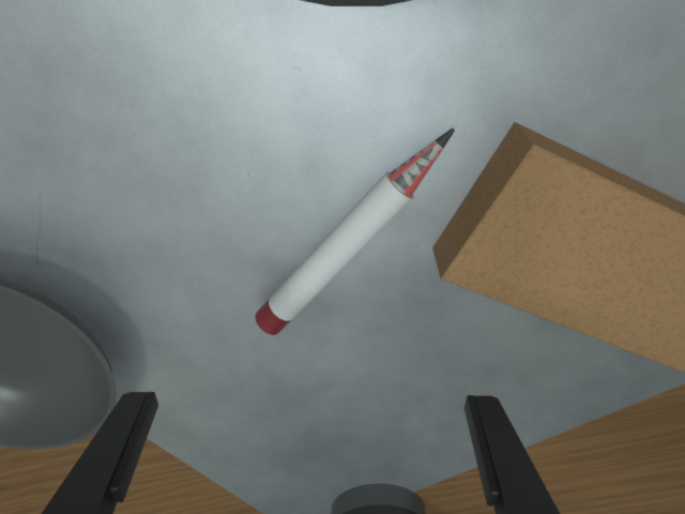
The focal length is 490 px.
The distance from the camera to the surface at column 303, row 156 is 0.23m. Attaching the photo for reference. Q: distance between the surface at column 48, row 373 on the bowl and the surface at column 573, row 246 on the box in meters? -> 0.307
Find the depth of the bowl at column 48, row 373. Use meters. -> 0.305
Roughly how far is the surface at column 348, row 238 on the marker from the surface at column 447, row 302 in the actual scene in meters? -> 0.078
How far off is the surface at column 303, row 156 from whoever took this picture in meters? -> 0.23
